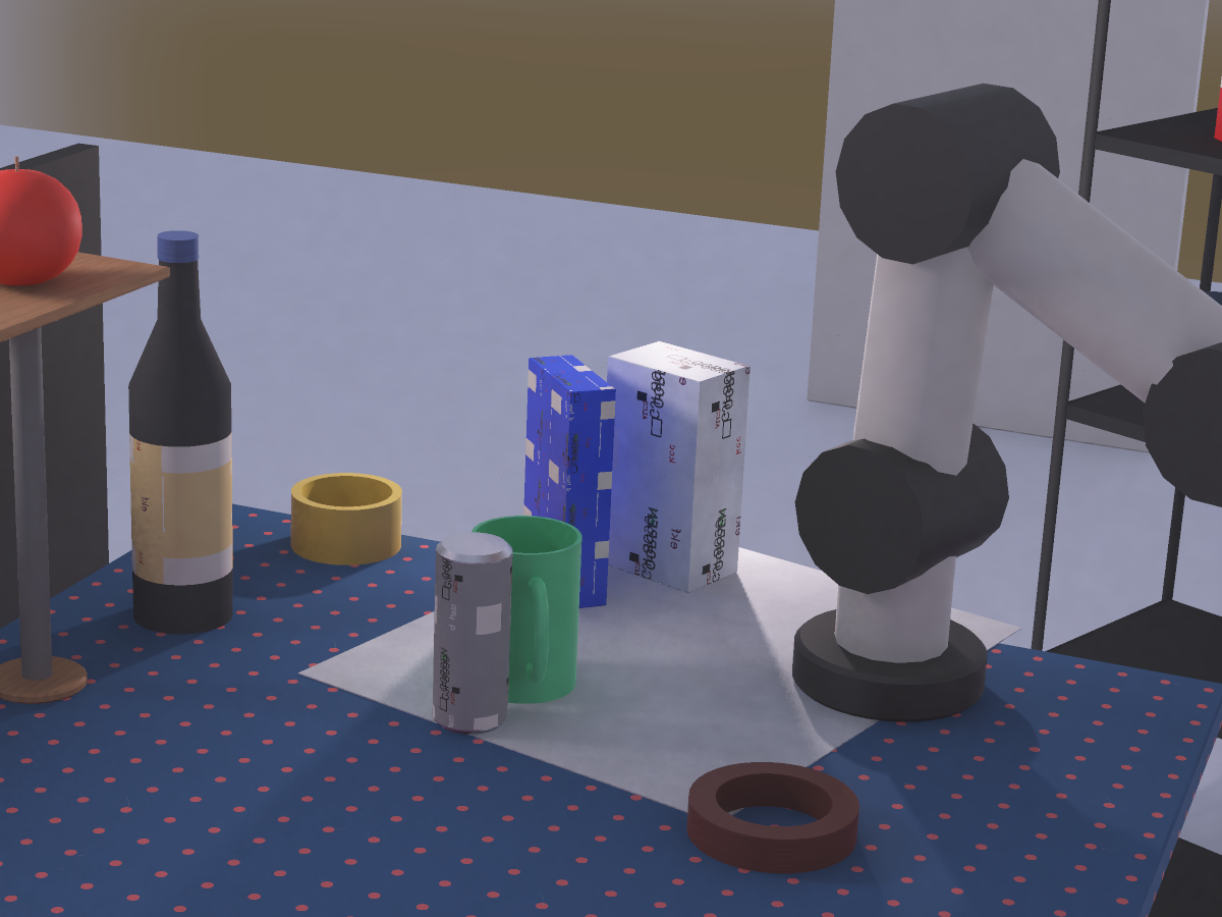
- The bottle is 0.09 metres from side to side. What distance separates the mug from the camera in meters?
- Roughly 2.1 metres.
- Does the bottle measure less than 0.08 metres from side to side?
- No.
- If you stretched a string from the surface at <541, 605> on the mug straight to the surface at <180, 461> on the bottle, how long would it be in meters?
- Roughly 0.37 metres.
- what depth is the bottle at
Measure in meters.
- Roughly 2.23 metres.
